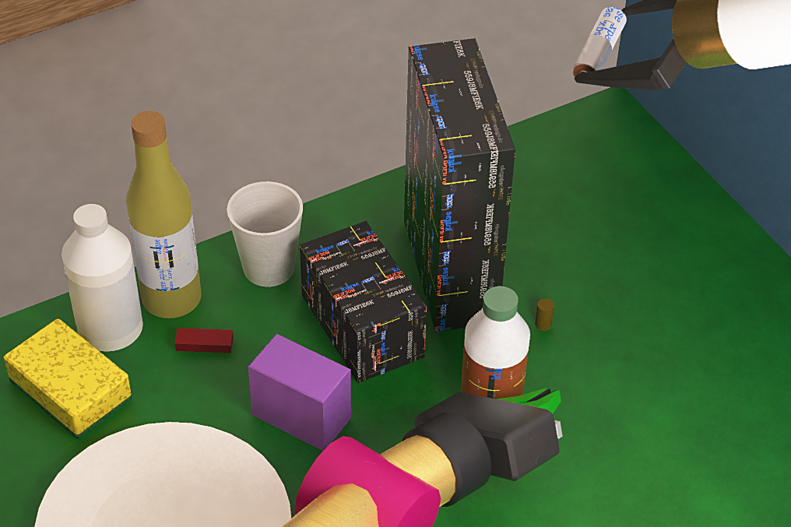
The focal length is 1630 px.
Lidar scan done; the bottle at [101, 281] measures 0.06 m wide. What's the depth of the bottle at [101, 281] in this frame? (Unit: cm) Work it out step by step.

Actual size = 6.0 cm, as given
Edge pixels: (67, 283), (134, 271)
Size in the image = √((134 - 67)² + (283 - 271)²) = 68 px
Distance = focal length · actual size / size in the image = 1630 · 6.0 / 68 = 143.8 cm
